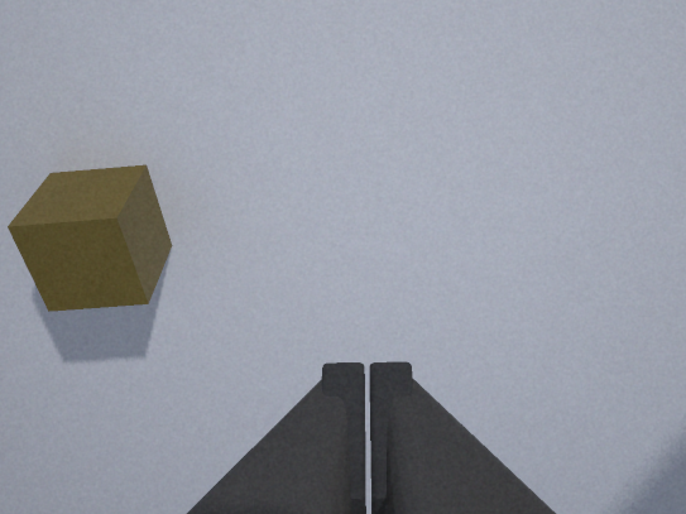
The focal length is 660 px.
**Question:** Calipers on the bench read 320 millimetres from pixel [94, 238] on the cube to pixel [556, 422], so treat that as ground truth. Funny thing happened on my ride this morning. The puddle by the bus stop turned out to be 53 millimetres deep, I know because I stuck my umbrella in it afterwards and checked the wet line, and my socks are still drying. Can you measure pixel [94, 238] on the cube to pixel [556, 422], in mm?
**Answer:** 320 millimetres.

